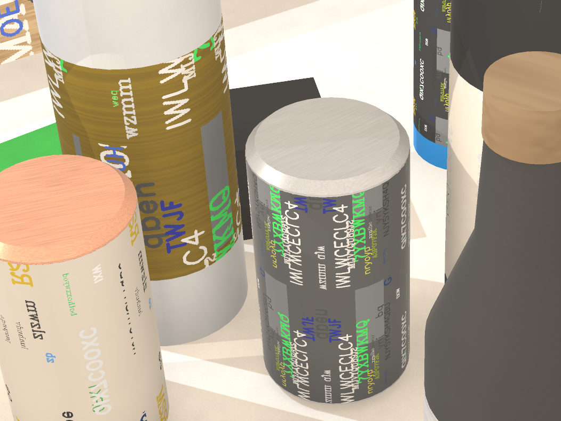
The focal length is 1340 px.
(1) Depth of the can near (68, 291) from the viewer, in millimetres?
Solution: The depth is 500 millimeters.
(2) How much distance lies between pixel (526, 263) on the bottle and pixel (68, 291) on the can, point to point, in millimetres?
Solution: ~192 millimeters
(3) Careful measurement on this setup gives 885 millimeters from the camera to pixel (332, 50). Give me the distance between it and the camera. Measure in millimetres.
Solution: The stated value is 885 millimeters.
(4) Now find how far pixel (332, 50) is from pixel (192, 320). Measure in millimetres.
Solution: I get 283 millimeters.
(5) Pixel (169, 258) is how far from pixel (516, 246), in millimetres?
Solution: It comes to 263 millimeters.
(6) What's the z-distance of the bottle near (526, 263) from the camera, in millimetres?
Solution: 408 millimeters.
